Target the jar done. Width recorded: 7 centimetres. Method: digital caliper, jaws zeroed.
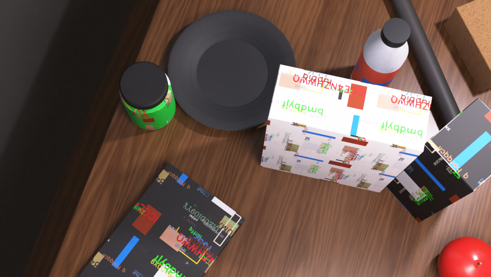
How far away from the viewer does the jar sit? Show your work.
Real span ≈ 7.0 cm (from the question)
Edges: (124, 106), (170, 84)
Apparent span = √((170 − 124)² + (106 − 84)²) = 51 px
Focal length ≈ 680 px
Depth = focal length × real span / apparent span = 680 × 7.0 / 51 = 93.3 cm
